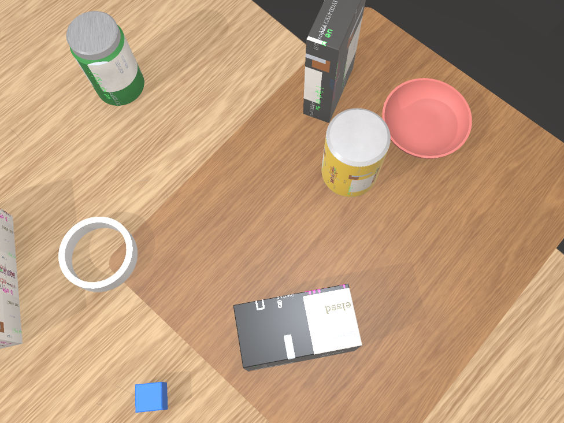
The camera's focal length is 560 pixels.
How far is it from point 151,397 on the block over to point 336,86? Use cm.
42.8

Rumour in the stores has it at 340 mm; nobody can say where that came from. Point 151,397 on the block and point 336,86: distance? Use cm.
42.8

